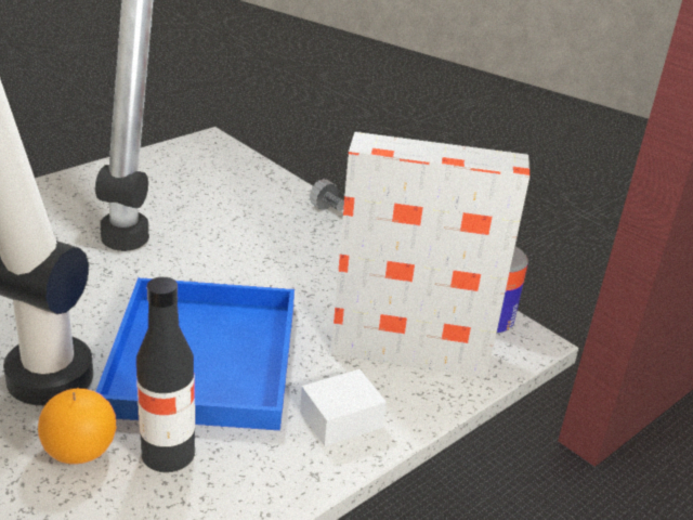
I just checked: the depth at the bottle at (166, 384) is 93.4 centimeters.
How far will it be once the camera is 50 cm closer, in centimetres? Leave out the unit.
43.4

